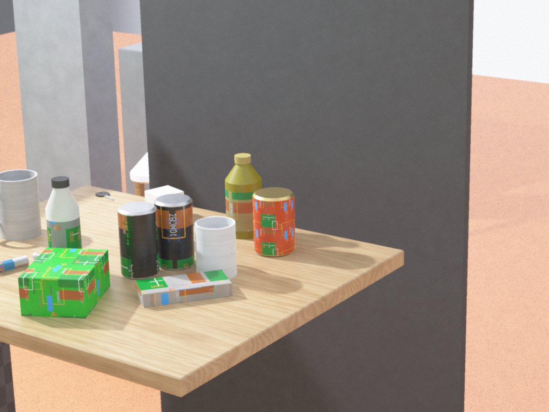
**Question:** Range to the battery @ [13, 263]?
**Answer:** 2.3m

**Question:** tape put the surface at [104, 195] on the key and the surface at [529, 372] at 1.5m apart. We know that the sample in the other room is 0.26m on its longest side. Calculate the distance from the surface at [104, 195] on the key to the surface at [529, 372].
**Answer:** 1.5m

